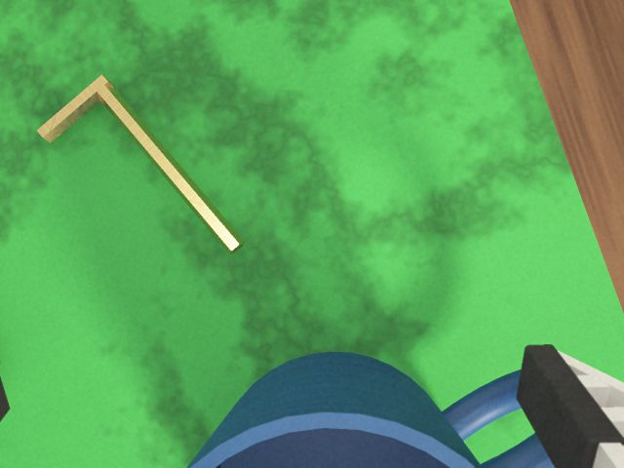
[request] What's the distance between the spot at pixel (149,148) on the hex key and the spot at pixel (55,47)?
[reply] approximately 5.6 cm
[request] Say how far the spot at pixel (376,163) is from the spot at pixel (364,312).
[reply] approximately 5.2 cm
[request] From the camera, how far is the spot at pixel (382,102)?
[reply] approximately 18 cm
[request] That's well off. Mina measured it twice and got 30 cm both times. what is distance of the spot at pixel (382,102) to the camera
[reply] 30 cm
